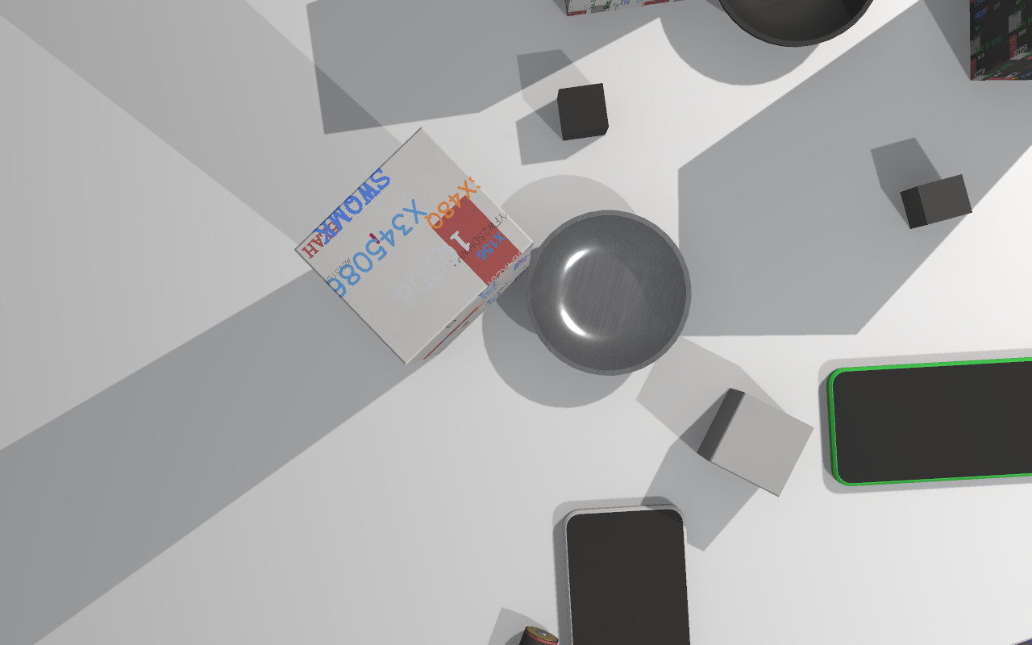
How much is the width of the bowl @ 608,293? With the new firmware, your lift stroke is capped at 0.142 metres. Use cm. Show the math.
Distance ~ 61.6 cm
Opposite edges: (526, 293), (690, 293)
Span in the image = 690 - 526 = 164 px
Focal length ~ 1070 px
Physical span = distance * span in the image / focal length = 61.6 * 164 / 1070 = 9.4 cm
